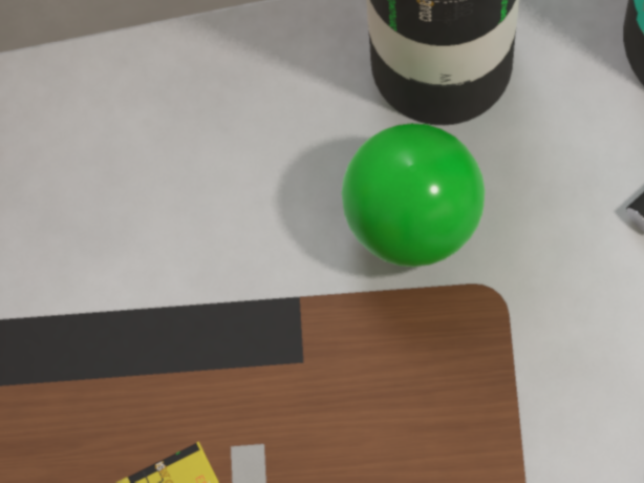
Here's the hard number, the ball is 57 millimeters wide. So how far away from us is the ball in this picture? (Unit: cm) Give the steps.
Physical span ≈ 5.7 cm (from the question)
Edges: (363, 244), (463, 144)
Span in the image = √((463 − 363)² + (244 − 144)²) = 141 px
Focal length ≈ 2130 px
Distance = focal length × physical span / span in the image = 2130 × 5.7 / 141 = 86.1 cm
